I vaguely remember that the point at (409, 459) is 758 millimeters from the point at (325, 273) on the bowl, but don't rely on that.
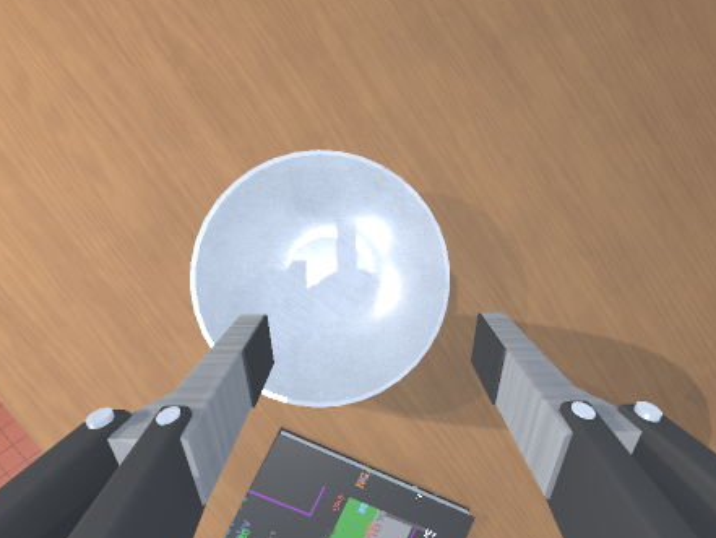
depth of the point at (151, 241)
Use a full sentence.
The point at (151, 241) has a depth from the camera of 231 millimeters.
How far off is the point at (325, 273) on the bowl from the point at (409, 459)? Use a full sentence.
Measured point to point, the point at (325, 273) on the bowl and the point at (409, 459) are 168 millimeters apart.
